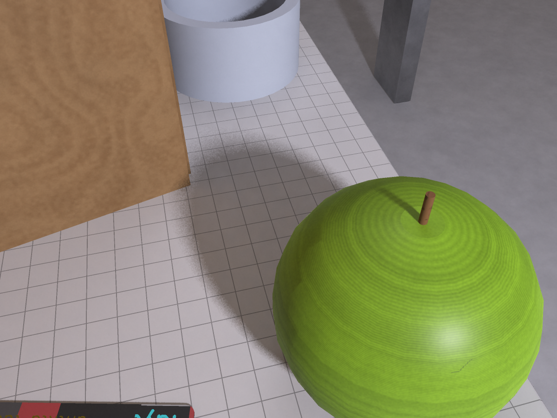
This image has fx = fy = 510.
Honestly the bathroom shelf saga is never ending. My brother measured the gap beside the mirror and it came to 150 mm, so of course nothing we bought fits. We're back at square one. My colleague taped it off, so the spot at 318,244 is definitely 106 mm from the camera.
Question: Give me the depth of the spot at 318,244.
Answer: 106 mm

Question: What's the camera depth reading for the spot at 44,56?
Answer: 137 mm

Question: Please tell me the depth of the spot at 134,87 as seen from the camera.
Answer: 156 mm

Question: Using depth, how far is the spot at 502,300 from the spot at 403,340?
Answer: 21 mm

